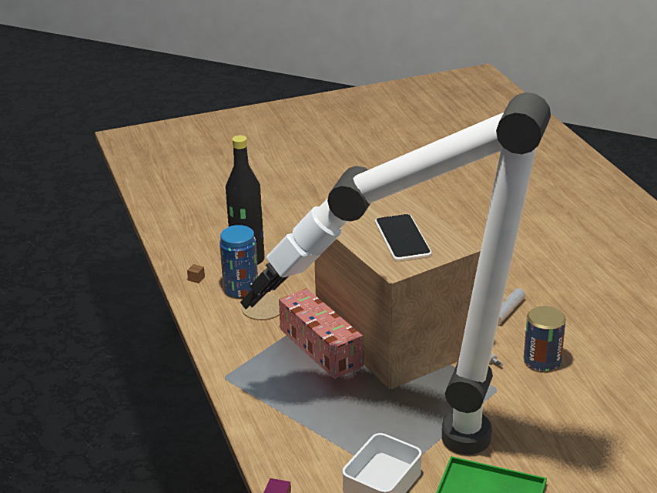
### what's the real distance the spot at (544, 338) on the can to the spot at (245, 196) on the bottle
That's roughly 0.71 m.

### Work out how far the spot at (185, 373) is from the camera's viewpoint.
Estimated at 3.43 m.

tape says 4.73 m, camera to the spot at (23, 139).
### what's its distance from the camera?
The stated value is 4.73 m.

